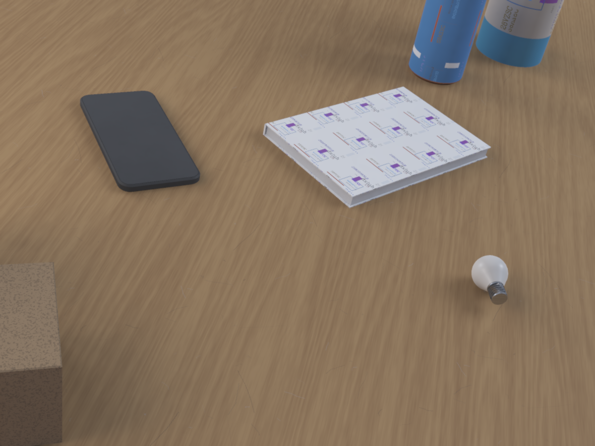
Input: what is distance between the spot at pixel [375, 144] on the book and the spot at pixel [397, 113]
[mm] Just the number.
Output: 76
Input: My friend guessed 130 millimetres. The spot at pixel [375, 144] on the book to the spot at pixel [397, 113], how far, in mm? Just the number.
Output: 76
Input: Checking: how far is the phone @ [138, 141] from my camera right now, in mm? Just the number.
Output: 801
